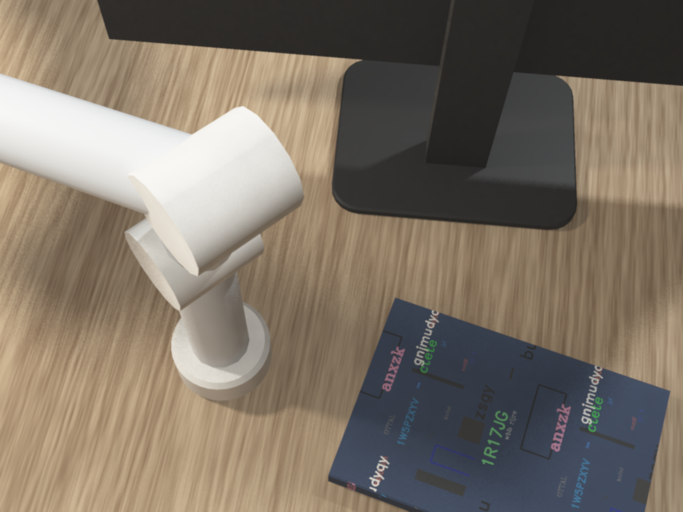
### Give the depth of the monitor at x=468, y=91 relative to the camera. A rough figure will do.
Approximately 74 cm

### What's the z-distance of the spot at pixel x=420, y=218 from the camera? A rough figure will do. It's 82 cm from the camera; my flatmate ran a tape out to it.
82 cm

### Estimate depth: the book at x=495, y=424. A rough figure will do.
Approximately 72 cm

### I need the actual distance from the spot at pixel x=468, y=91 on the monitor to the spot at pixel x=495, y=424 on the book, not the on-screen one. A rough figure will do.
Approximately 27 cm

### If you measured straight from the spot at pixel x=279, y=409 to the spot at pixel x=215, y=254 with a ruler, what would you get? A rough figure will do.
Approximately 32 cm

